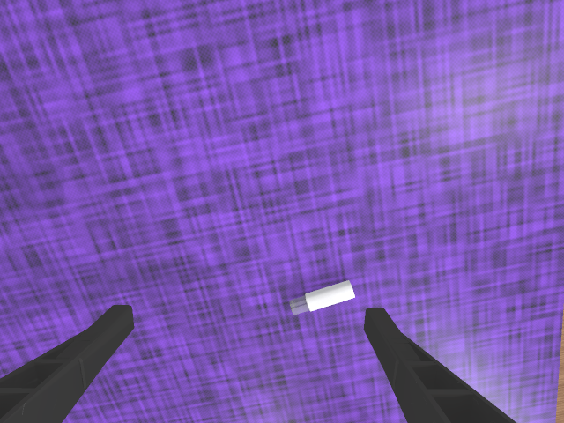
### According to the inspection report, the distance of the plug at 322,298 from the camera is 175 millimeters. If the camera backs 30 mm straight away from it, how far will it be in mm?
205 mm.

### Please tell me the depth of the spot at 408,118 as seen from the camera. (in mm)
Approx. 157 mm.

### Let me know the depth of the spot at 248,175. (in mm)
Approx. 163 mm.

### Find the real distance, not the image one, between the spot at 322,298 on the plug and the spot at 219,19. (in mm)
Approx. 175 mm.

